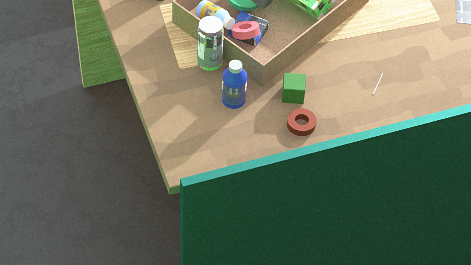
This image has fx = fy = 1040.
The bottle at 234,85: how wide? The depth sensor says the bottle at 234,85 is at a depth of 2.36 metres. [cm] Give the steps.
Depth ≈ 236.0 cm (your figure)
Opposite edges: (222, 83), (246, 84)
Span in pixels = √((246 − 222)² + (84 − 83)²) = 24 px
Physical span = depth × span in pixels / focal length = 236.0 × 24 / 1040 = 5.4 cm
